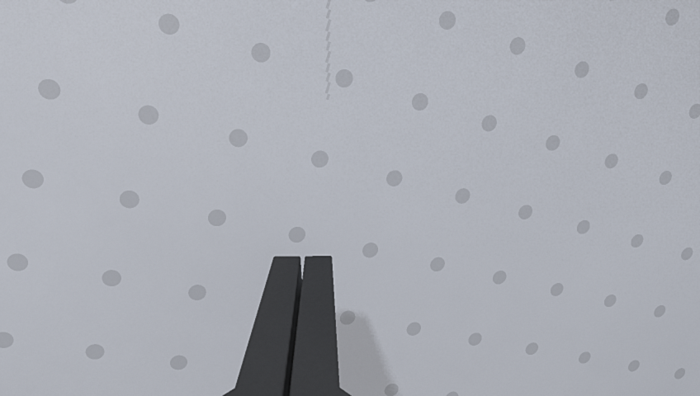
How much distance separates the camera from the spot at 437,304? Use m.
0.143 m

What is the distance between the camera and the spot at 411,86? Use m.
0.124 m

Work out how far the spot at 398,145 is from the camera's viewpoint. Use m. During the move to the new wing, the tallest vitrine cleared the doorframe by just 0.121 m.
0.128 m

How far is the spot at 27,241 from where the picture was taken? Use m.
0.114 m

